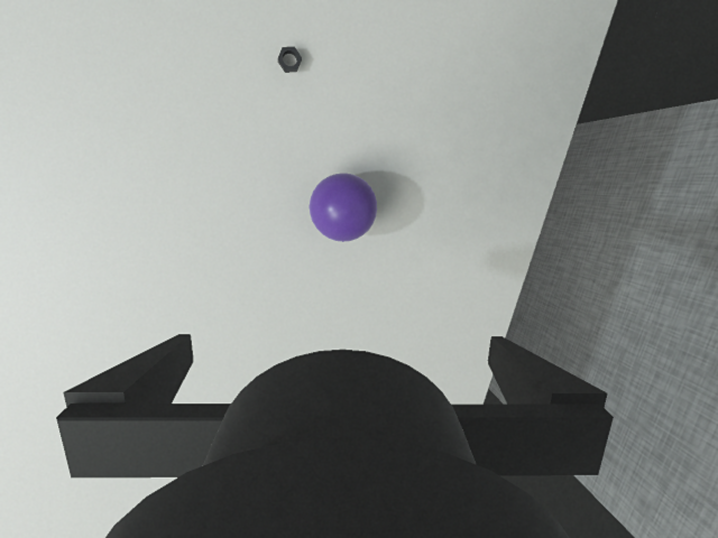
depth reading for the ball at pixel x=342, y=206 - 0.235 meters
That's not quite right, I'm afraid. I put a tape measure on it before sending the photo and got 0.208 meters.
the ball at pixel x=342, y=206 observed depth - 0.208 meters
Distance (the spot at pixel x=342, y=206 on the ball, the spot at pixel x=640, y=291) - 0.513 meters
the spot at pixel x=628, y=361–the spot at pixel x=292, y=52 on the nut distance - 0.56 meters
